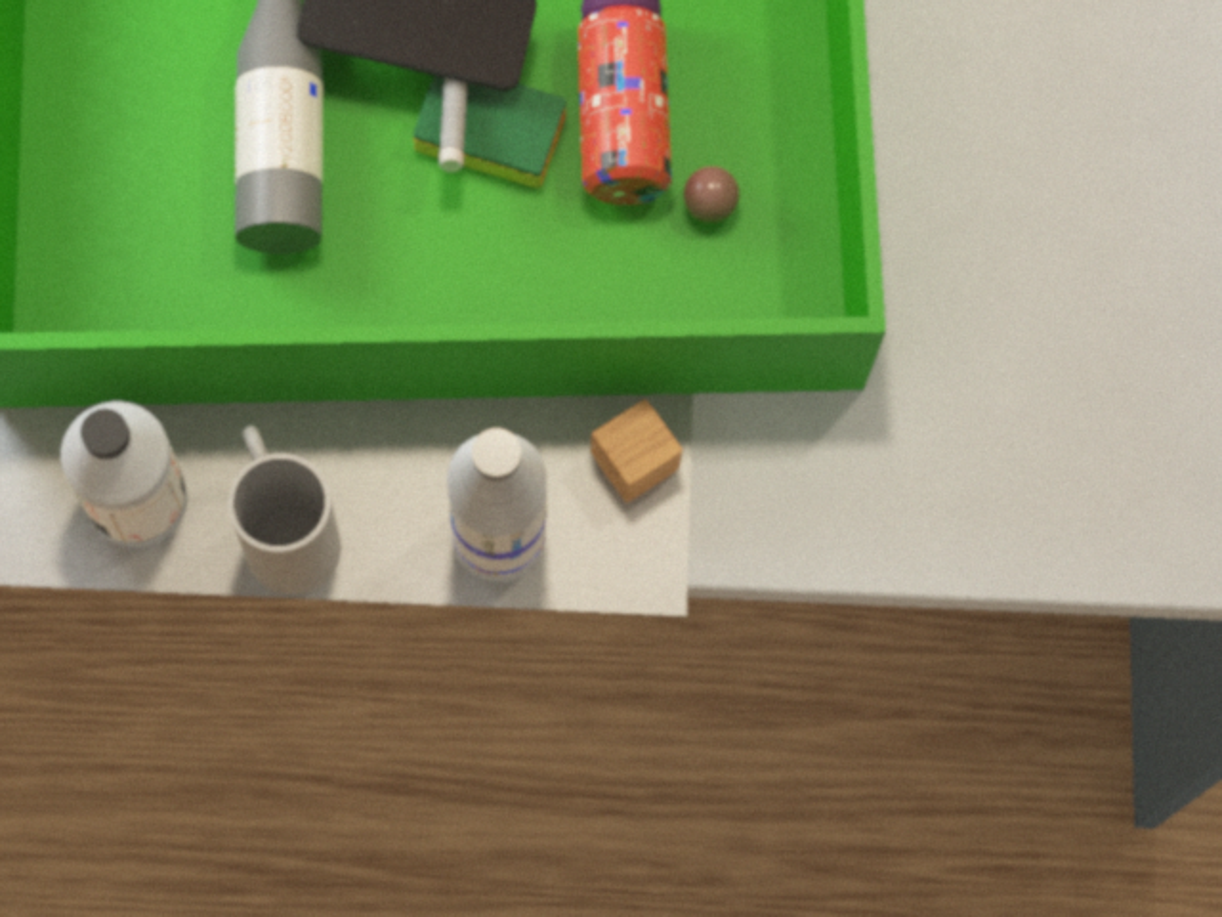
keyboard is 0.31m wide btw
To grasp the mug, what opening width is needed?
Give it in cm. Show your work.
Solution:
Distance from the camera ≈ 176.2 cm
Edge pixels: (231, 521), (329, 496)
Apparent span = √((329 − 231)² + (521 − 496)²) = 101 px
Focal length ≈ 2680 px
True span = distance from the camera × apparent span ÷ focal length = 176.2 × 101 ÷ 2680 = 6.6 cm
